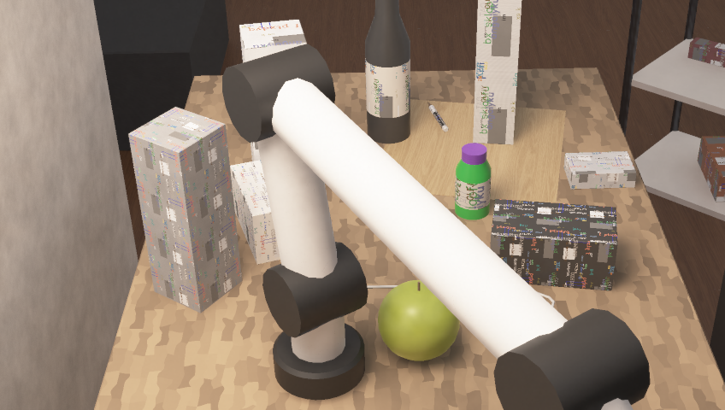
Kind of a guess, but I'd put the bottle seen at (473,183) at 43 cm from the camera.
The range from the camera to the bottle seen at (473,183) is 128.5 cm.
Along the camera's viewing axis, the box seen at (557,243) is 116.7 cm out.
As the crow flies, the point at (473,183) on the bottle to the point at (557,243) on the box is 15.7 cm.
